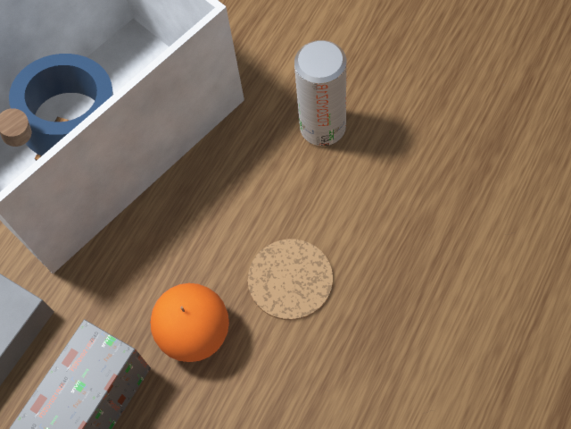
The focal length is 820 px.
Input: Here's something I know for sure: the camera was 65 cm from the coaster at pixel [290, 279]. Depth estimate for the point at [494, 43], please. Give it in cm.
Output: 73.7 cm
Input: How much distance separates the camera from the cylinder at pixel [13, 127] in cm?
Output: 60.4 cm
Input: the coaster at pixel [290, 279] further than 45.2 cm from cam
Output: yes
